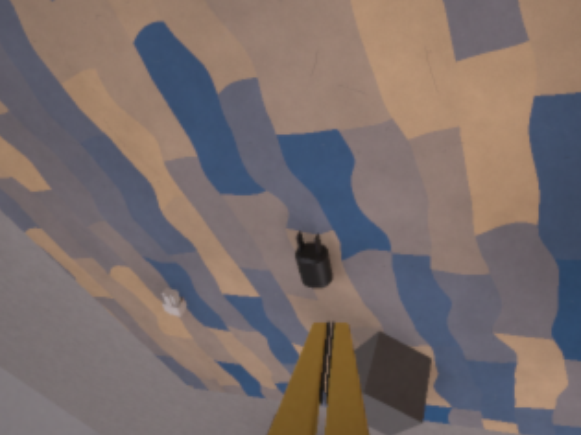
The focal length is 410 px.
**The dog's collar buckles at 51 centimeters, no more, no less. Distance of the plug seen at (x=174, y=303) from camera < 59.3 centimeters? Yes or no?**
yes

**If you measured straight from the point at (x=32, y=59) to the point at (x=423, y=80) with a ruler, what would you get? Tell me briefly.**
It comes to 23.6 centimeters.

